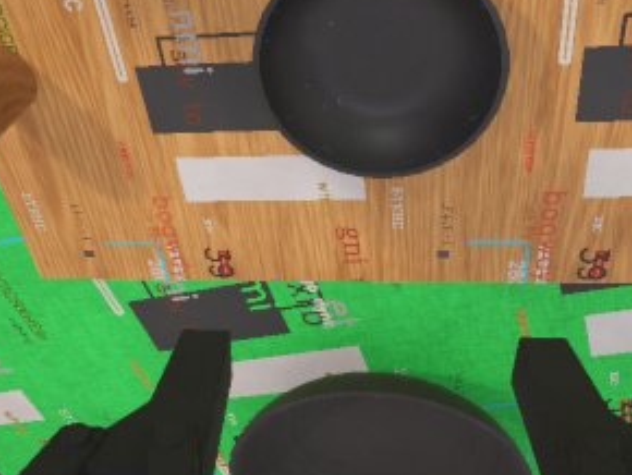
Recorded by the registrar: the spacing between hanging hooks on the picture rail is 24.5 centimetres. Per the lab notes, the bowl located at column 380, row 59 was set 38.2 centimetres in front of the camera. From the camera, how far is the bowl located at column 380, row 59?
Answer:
38.2 centimetres
